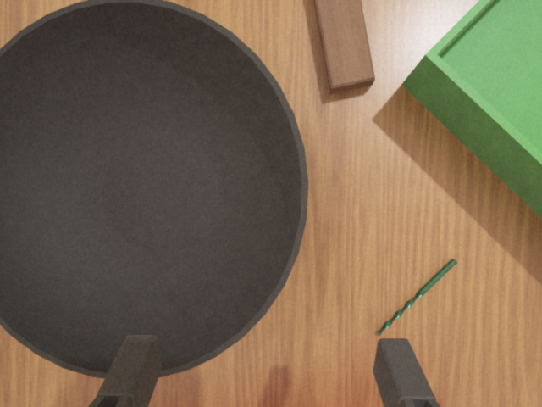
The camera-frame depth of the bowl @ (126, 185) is 22.2 cm.
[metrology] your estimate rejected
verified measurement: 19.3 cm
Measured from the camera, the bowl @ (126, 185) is 19.3 cm away.
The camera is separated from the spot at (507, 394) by 17.6 cm.
